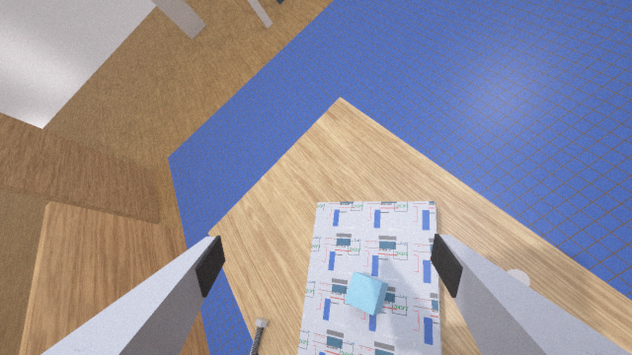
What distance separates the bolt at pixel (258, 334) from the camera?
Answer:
0.348 m
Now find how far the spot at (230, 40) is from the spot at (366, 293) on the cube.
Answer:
2.341 m
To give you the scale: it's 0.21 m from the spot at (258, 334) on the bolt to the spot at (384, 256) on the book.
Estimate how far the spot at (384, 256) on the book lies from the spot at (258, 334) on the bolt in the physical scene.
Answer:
0.21 m
